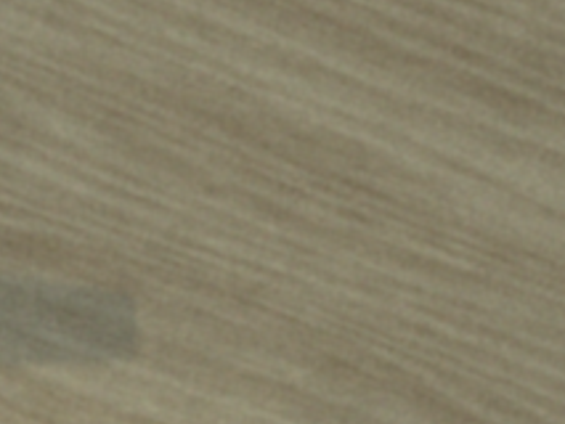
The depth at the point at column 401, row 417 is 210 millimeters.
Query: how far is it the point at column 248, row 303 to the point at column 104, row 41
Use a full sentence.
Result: The vector from the point at column 248, row 303 to the point at column 104, row 41 has a length of 58 millimeters.
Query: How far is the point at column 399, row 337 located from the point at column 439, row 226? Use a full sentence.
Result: As the crow flies, the point at column 399, row 337 to the point at column 439, row 226 is 24 millimeters.
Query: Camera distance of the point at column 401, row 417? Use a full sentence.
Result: The camera is separated from the point at column 401, row 417 by 210 millimeters.
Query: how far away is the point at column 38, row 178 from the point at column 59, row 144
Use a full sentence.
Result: Between the point at column 59, row 144 and the point at column 38, row 178, the distance is 8 millimeters.
